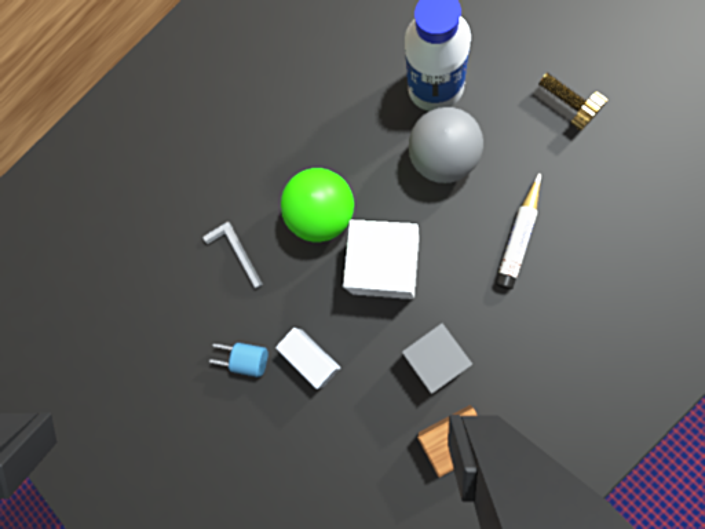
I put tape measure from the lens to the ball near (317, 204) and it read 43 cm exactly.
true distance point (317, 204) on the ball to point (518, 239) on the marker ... 16.9 cm
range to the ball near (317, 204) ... 43 cm
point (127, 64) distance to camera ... 54.7 cm
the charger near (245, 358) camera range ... 45.6 cm
